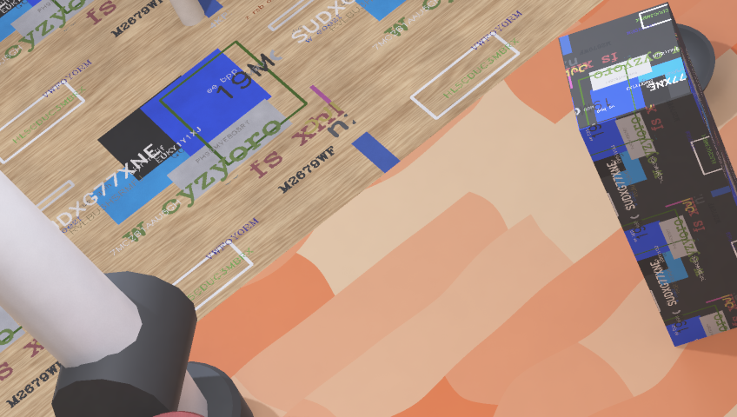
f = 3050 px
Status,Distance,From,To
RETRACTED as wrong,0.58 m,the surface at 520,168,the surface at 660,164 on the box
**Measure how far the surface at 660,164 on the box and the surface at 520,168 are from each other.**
About 0.27 m, straight-line.

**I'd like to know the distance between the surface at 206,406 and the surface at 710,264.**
Just about 0.33 m.

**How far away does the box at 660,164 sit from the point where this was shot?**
Approximately 1.74 m.

